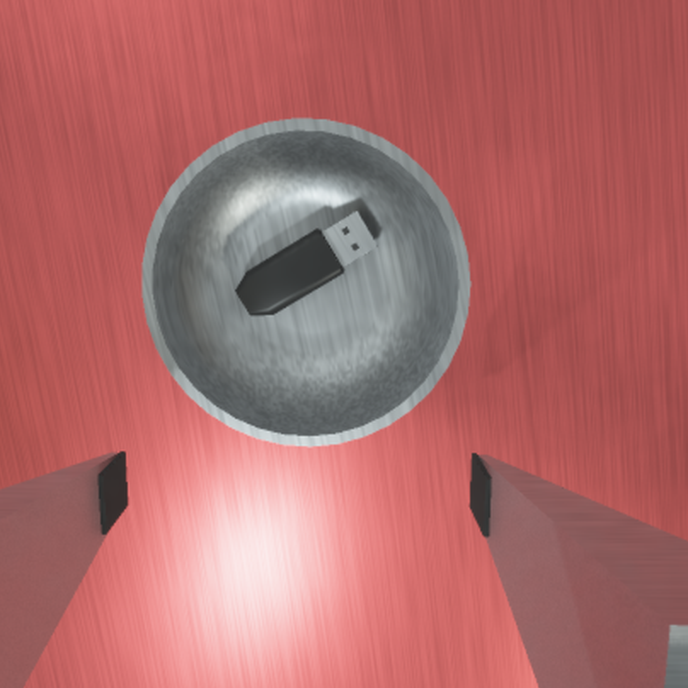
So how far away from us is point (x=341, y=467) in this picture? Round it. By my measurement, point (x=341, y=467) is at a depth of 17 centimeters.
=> 17 centimeters
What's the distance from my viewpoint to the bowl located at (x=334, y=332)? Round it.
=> ~16 centimeters
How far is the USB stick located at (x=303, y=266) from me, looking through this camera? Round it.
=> ~14 centimeters
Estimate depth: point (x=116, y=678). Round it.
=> ~19 centimeters
